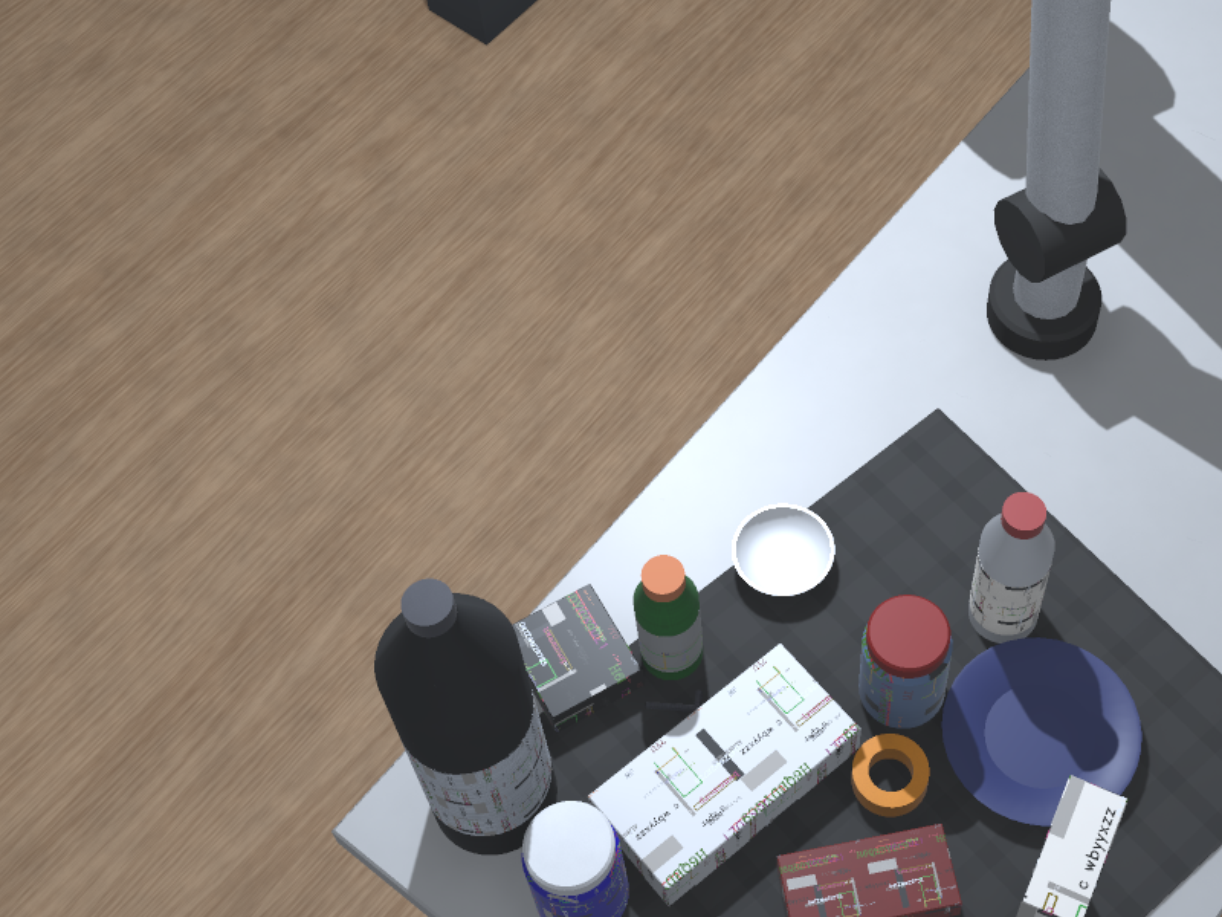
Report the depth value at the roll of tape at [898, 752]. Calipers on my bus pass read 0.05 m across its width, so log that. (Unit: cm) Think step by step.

True size ≈ 5.3 cm
Edge pixels: (853, 775), (927, 775)
Size in the image = 927 − 853 = 74 px
Focal length ≈ 1940 px
Depth = focal length × true size / size in the image = 1940 × 5.3 / 74 = 138.9 cm
